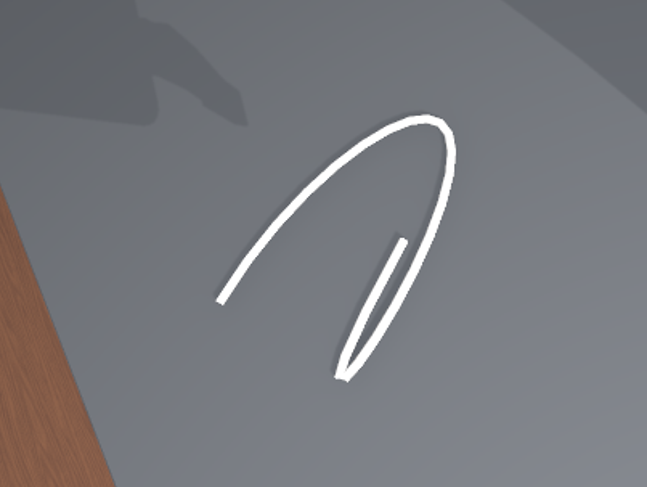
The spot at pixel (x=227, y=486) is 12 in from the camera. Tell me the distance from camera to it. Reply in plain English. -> 12 in.
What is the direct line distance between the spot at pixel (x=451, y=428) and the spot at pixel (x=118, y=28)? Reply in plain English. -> I get 13 in.
